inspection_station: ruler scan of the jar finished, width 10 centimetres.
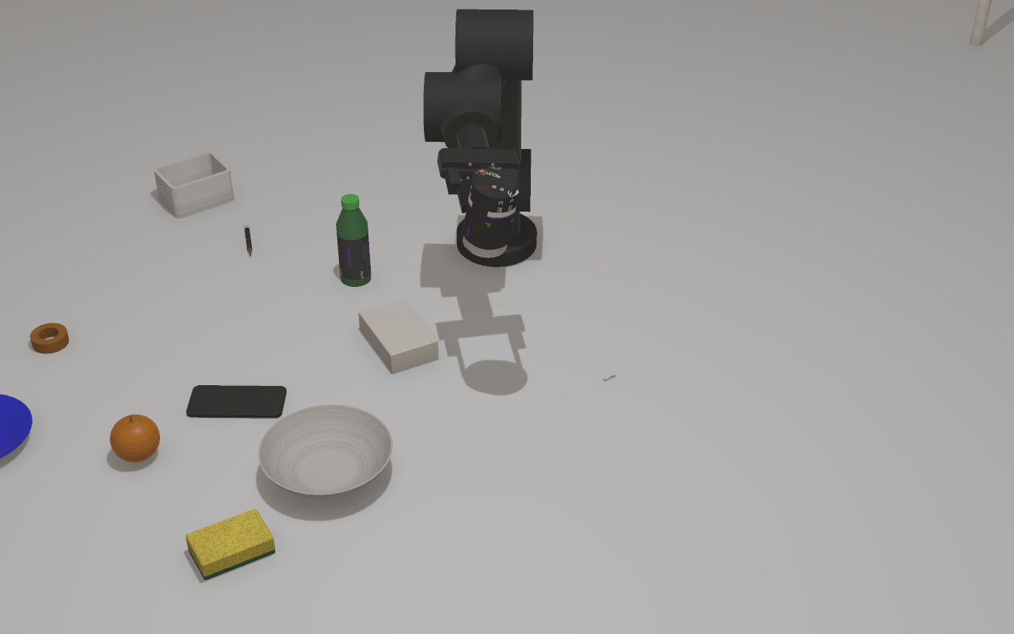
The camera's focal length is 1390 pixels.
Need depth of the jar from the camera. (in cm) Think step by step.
Physical size = 10.0 cm (your figure)
Edges: (467, 207), (514, 217)
Size in the image = √((514 - 467)² + (217 - 207)²) = 48 px
Distance = focal length · physical size / size in the image = 1390 · 10.0 / 48 = 289.6 cm
